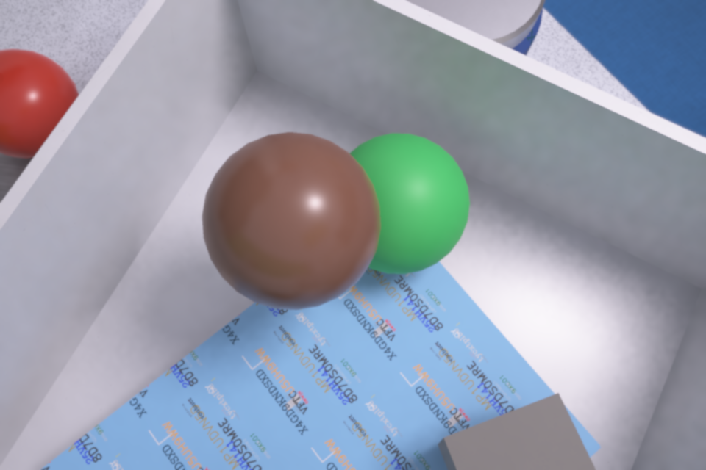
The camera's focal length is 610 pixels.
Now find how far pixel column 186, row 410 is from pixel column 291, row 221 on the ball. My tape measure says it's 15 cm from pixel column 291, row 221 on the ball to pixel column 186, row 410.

15 cm

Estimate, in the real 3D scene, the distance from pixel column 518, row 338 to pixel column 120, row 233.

~23.2 cm

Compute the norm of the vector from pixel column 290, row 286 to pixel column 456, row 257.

~16.2 cm

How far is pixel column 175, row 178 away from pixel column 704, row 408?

~30.7 cm

